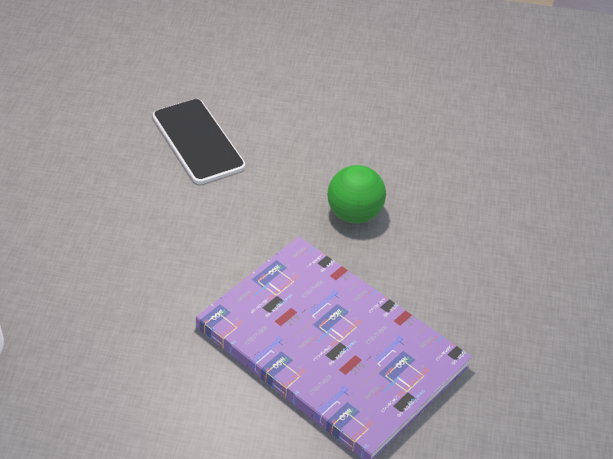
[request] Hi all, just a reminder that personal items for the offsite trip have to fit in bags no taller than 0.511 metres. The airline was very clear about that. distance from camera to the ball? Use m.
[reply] ~1.169 metres
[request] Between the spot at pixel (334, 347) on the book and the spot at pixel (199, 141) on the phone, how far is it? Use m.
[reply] ~0.354 metres
